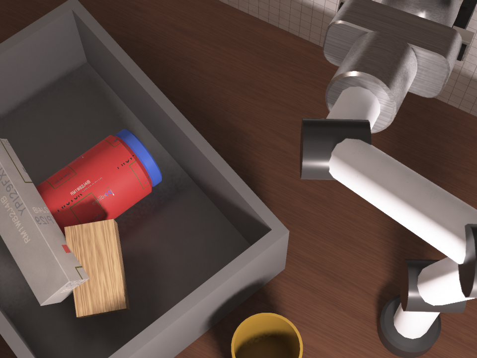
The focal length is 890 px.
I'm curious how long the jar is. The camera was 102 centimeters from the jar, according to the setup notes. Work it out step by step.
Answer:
Distance = 102.0 cm, as given
Endpoints: (54, 217), (148, 151)
Apparent size = √((148 - 54)² + (217 - 151)²) = 115 px
Real size = distance · apparent size / focal length = 102.0 · 115 / 890 = 13.2 cm
